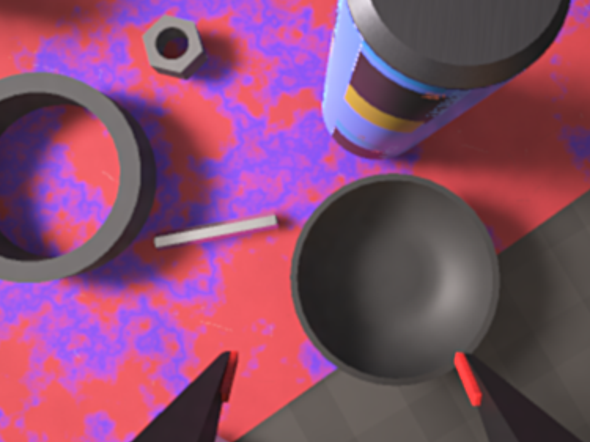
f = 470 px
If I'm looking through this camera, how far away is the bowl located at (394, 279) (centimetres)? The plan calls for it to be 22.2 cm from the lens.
23

